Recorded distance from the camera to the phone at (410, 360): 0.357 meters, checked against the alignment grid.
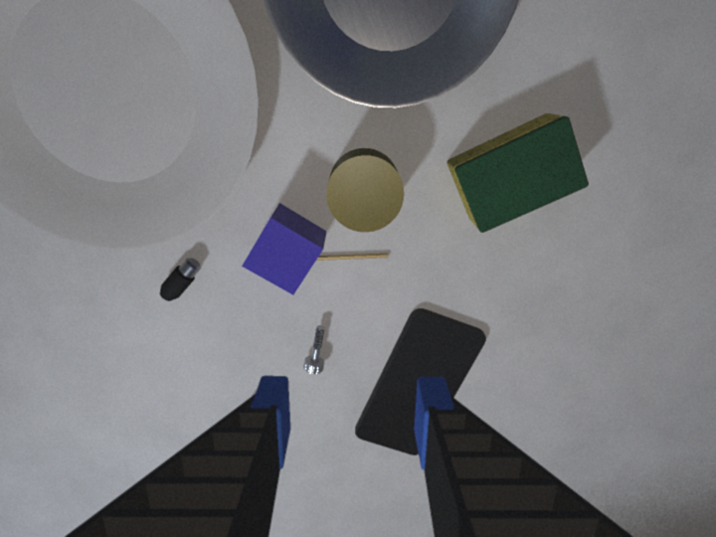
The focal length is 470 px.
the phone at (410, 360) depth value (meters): 0.357
